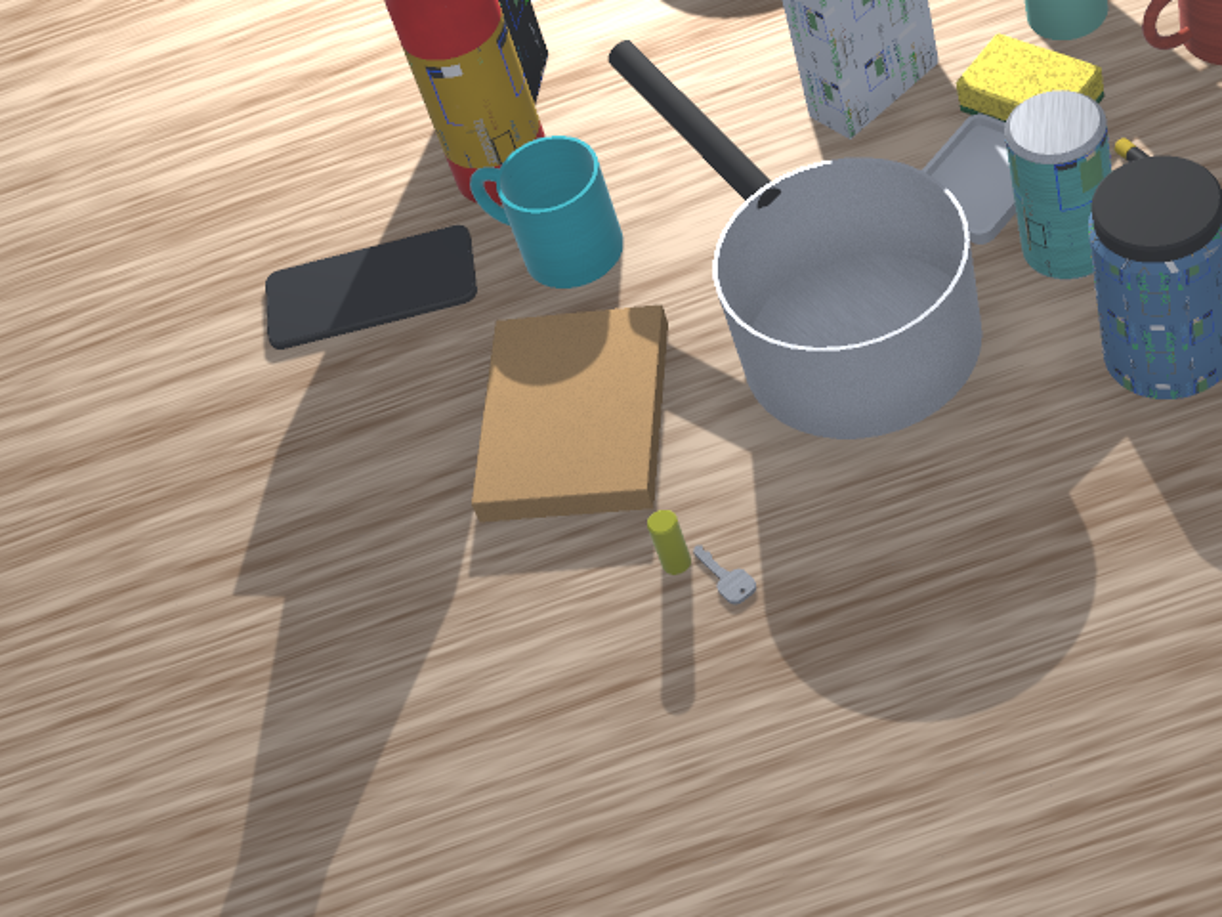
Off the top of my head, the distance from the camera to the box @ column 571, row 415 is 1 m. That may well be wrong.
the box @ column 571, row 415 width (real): 0.13 m
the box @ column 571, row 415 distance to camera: 1.72 m
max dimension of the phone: 0.16 m
